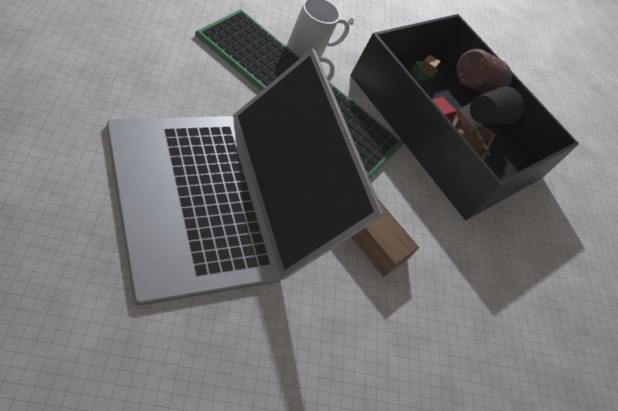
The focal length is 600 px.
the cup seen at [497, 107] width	0.068 m
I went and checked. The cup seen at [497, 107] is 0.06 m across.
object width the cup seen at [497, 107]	0.06 m
